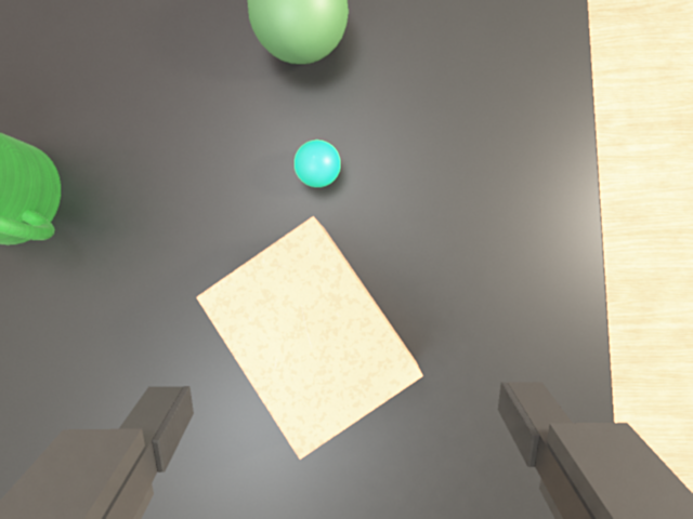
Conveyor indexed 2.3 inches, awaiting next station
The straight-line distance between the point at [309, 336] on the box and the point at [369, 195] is 4.8 inches.
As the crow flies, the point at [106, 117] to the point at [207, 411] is 9.8 inches.
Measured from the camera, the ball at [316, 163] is 12.2 inches away.
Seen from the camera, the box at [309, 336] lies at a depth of 10.9 inches.
